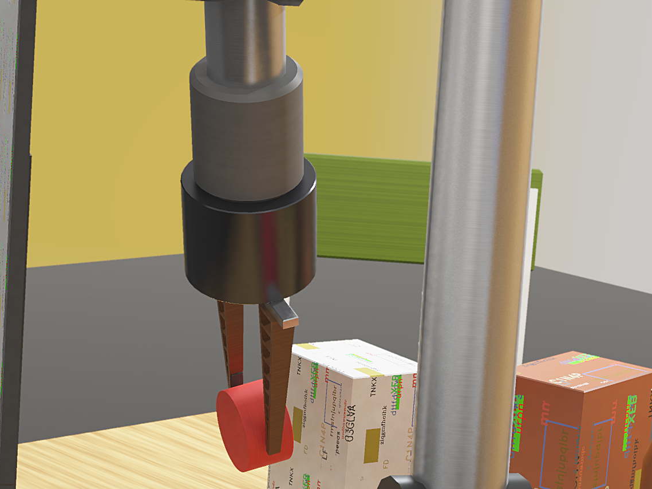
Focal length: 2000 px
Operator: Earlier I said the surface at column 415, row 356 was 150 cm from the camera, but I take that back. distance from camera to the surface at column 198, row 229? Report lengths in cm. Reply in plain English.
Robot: 108.6 centimeters from the camera.
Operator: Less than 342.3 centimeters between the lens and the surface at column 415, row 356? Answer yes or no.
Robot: no
